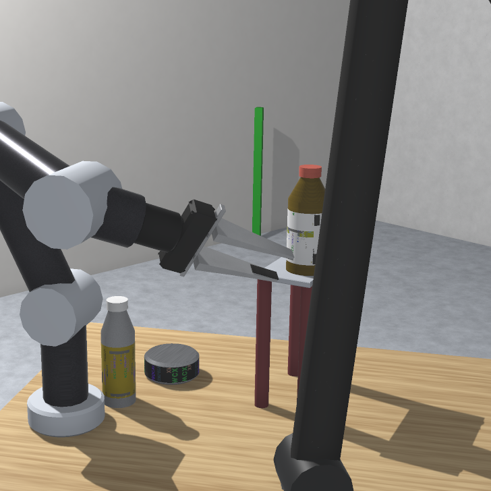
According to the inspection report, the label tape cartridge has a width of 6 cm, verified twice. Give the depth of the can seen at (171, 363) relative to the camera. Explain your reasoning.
Physical size ≈ 8.3 cm
Opposite edges: (144, 364), (199, 364)
Size in pixels = 199 − 144 = 55 px
Focal length ≈ 840 px
Depth = focal length × physical size / size in pixels = 840 × 8.3 / 55 = 126.8 cm
